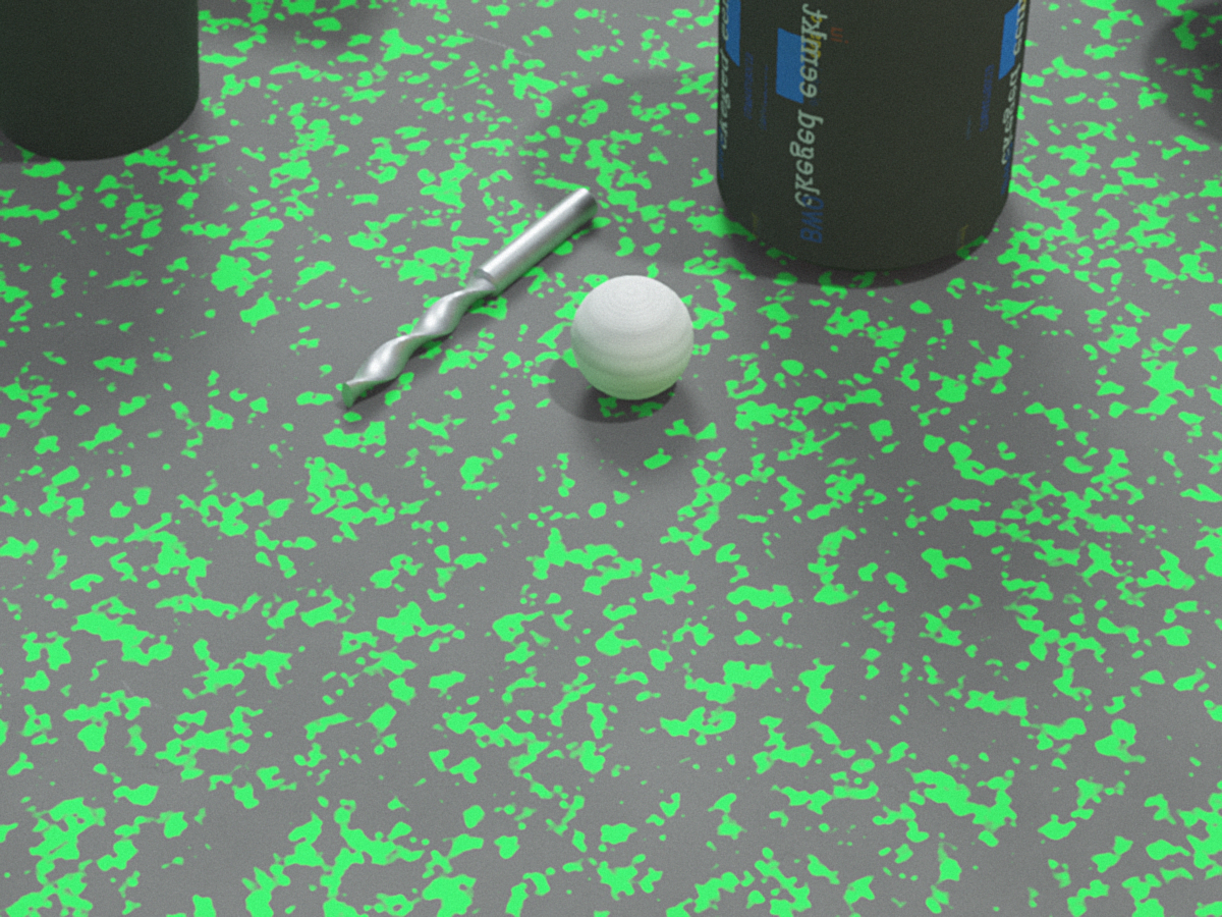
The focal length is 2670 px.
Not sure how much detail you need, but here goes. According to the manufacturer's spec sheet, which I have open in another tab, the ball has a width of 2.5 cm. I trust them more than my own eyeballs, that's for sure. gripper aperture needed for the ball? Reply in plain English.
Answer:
That's given as 2.5 cm.
